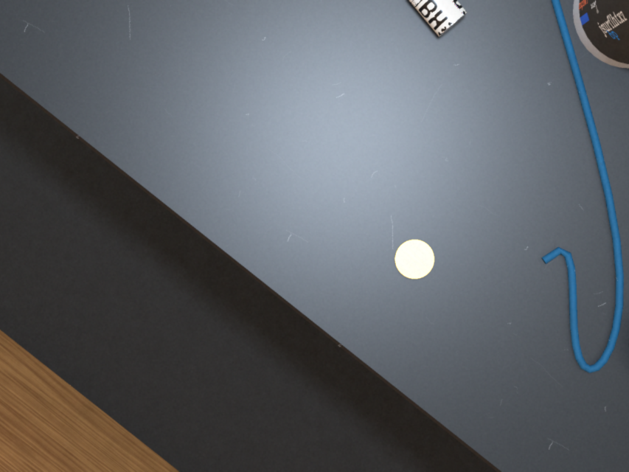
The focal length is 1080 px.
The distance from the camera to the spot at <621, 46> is 59 cm.
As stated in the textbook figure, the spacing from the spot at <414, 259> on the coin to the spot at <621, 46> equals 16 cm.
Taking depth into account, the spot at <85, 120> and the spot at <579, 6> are 28.2 cm apart.
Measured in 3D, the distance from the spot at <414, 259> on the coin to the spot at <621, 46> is 16 cm.
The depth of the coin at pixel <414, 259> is 61.2 cm.
